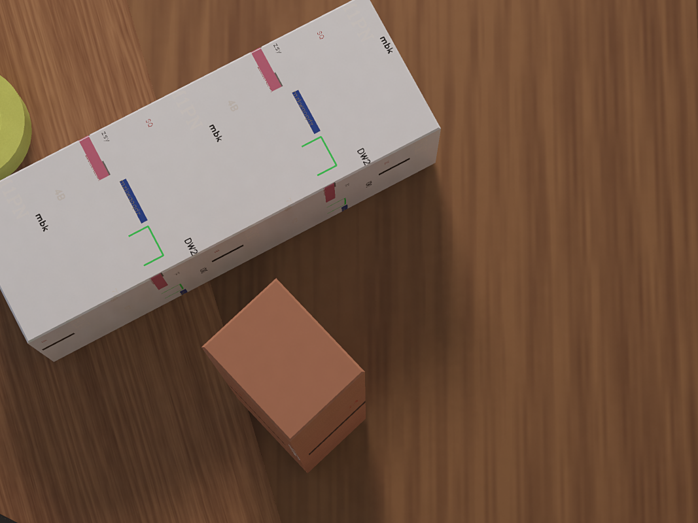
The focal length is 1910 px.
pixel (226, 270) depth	0.892 metres
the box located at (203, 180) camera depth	0.832 metres
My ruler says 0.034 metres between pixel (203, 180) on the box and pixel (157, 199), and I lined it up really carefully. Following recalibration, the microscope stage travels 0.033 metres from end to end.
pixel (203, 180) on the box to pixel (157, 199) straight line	0.034 metres
